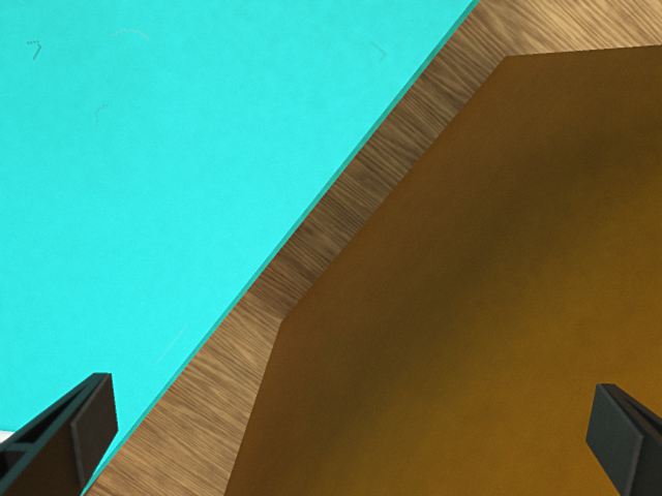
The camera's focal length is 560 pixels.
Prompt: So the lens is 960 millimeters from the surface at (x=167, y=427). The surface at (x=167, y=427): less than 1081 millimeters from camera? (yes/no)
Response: yes

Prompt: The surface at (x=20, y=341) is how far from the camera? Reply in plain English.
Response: The depth of the surface at (x=20, y=341) is 163 millimeters.

